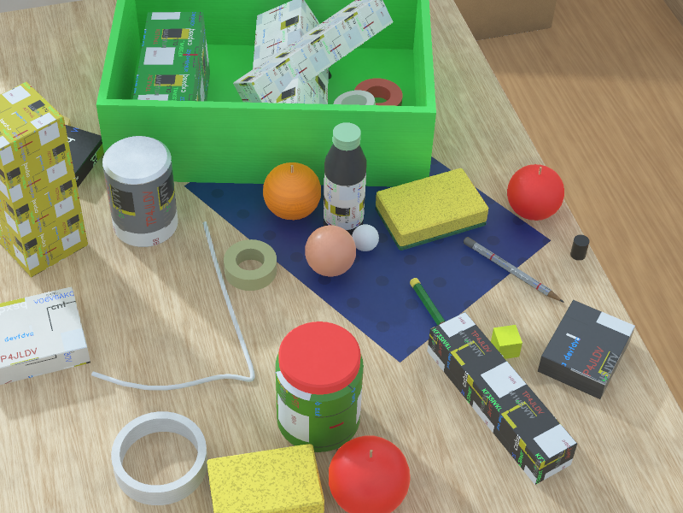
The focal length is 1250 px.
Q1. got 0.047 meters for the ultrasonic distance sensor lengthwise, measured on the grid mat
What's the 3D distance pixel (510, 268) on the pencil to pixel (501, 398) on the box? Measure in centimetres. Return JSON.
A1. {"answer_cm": 20.2}

